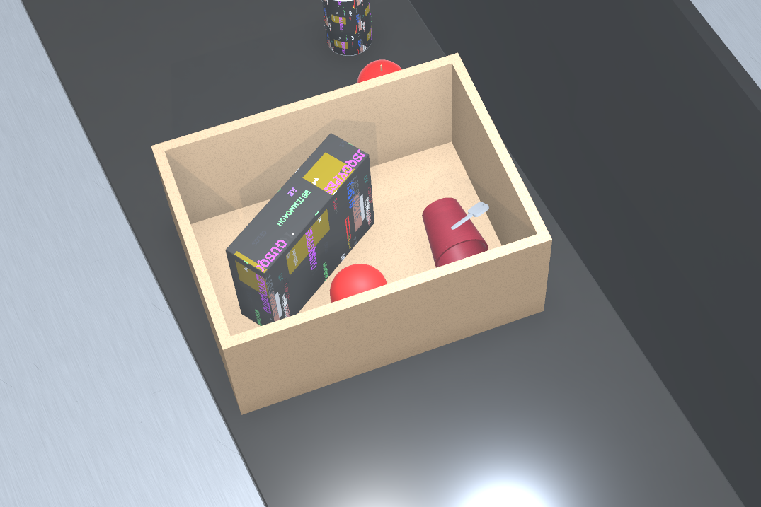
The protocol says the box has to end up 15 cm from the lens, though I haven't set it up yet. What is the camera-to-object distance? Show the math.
True size ≈ 24.0 cm
Opposite edges: (239, 305), (369, 161)
Size in the image = √((369 - 239)² + (305 - 161)²) = 194 px
Focal length ≈ 1430 px
Distance from the camera = focal length × true size / size in the image = 1430 × 24.0 / 194 = 176.9 cm
